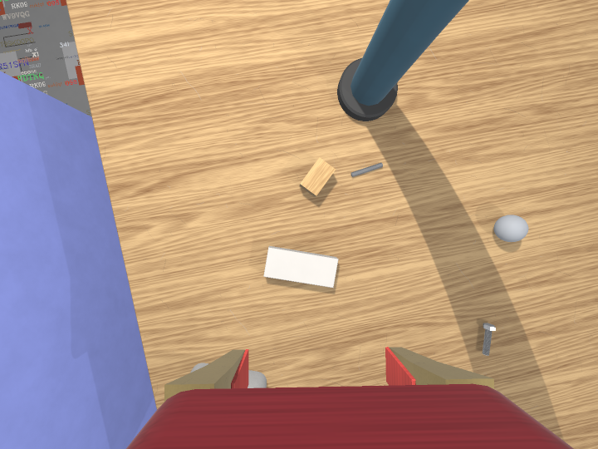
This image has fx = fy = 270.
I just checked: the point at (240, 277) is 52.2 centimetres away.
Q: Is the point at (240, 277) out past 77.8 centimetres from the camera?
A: No.
